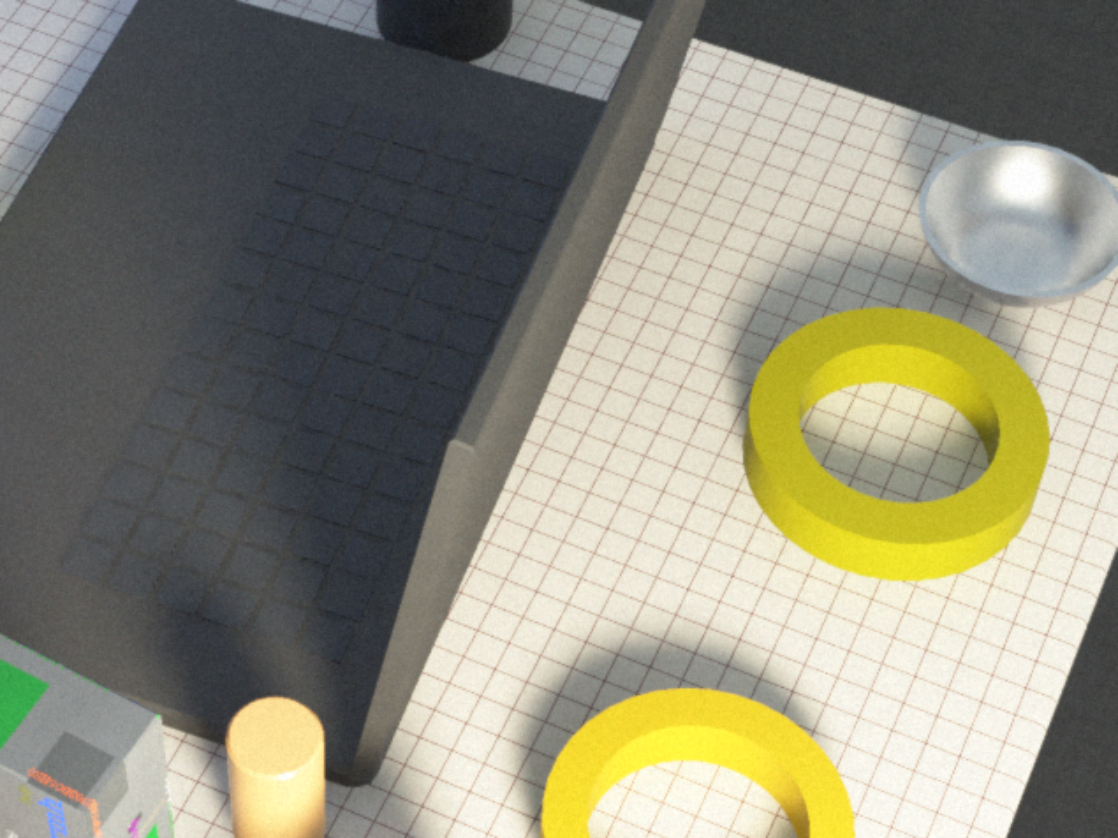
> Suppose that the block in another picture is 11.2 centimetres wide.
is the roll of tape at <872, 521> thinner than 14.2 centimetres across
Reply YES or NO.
YES
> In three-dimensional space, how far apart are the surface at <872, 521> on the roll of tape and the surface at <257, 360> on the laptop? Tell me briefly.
roughly 24.5 centimetres
